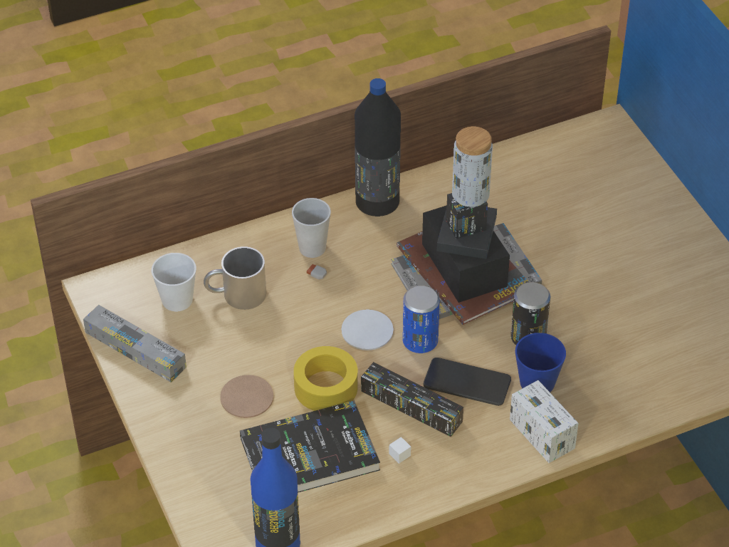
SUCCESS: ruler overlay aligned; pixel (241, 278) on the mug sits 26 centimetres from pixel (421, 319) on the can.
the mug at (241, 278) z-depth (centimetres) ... 258
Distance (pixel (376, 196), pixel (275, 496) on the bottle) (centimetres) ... 62
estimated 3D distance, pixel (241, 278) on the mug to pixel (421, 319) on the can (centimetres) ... 26
